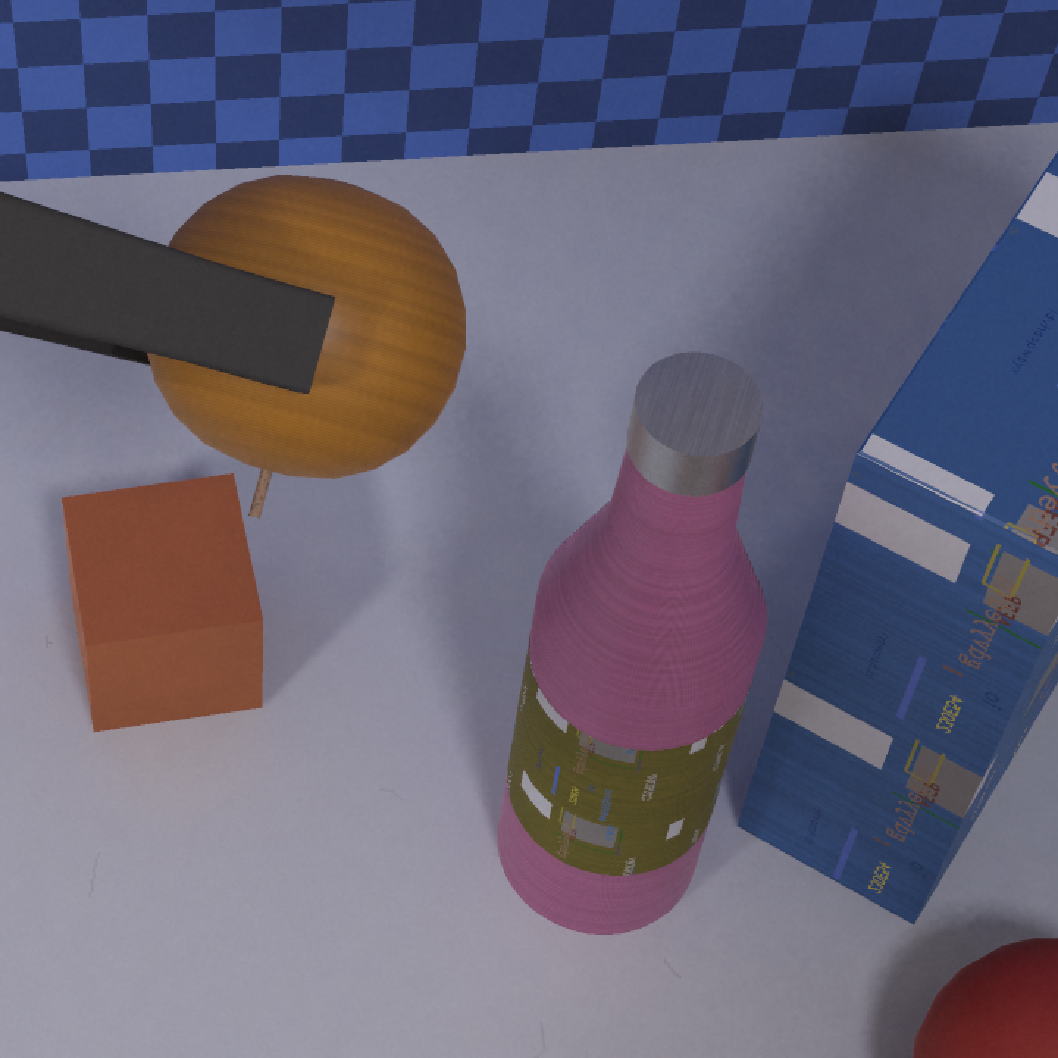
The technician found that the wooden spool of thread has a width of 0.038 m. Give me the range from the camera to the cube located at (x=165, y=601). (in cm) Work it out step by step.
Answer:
True size ≈ 5.4 cm
Opposite edges: (75, 615), (256, 588)
Size in the image = √((256 - 75)² + (615 - 588)²) = 183 px
Focal length ≈ 2870 px
Distance = focal length × true size / size in the image = 2870 × 5.4 / 183 = 84.7 cm
